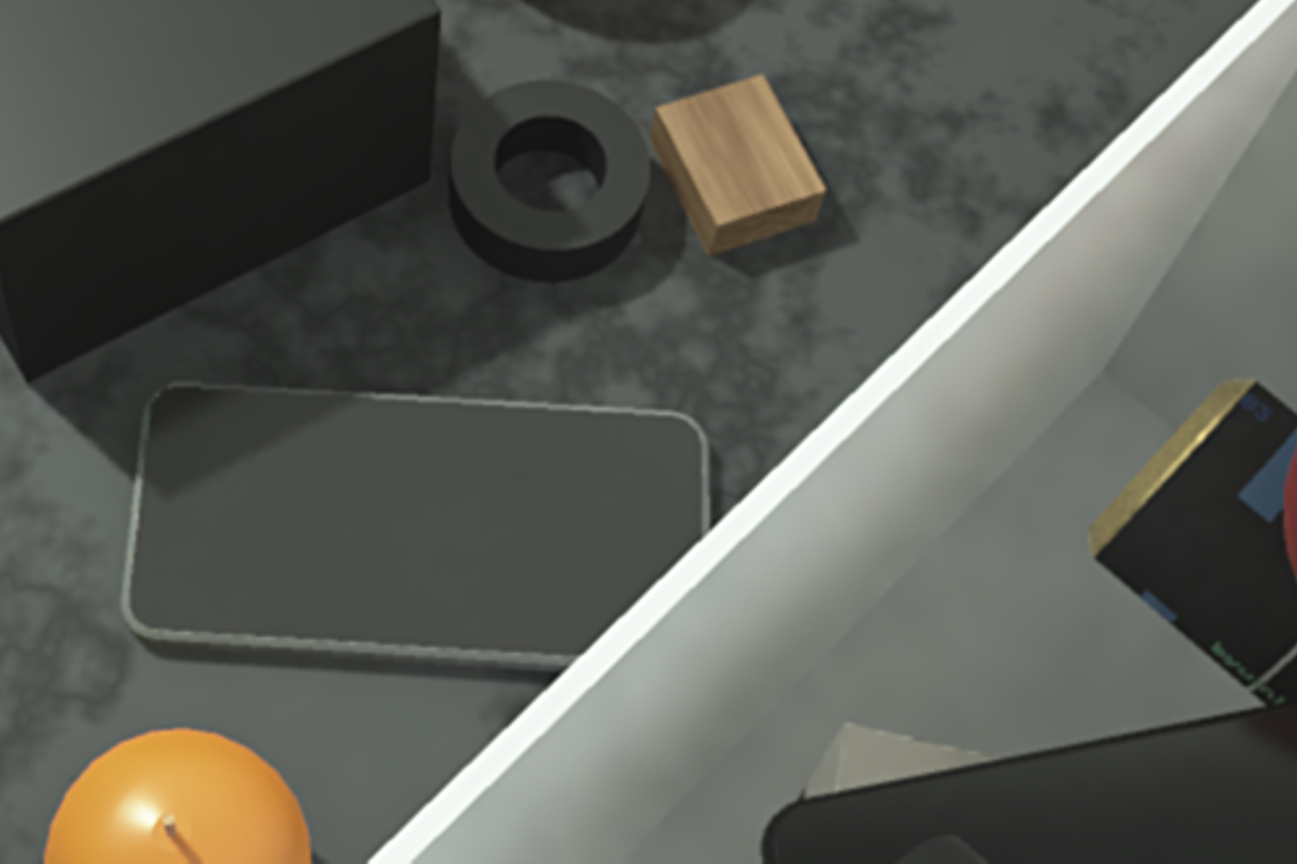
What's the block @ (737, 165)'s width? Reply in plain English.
I'd say 3.8 centimeters.
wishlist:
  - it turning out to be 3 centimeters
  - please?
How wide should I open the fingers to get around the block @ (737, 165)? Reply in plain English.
roughly 3.8 centimeters
